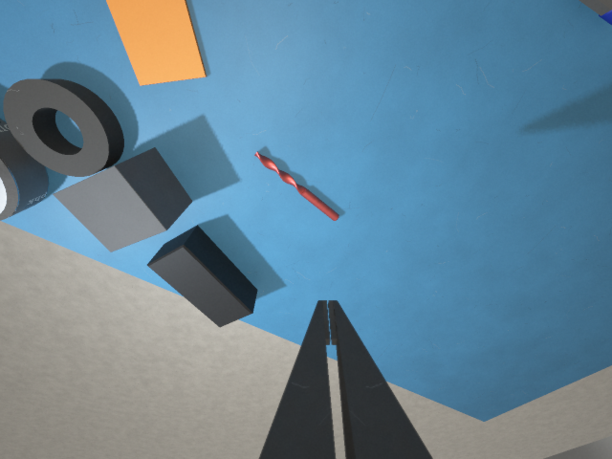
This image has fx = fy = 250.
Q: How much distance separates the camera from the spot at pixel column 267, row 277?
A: Approx. 27.6cm.
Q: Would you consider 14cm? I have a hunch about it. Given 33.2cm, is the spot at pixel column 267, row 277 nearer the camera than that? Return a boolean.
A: True
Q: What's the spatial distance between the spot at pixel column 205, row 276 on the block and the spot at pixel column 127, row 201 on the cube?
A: Approx. 9cm.
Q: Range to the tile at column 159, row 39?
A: Approx. 16.3cm.
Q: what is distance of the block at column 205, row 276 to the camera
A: Approx. 22.6cm.
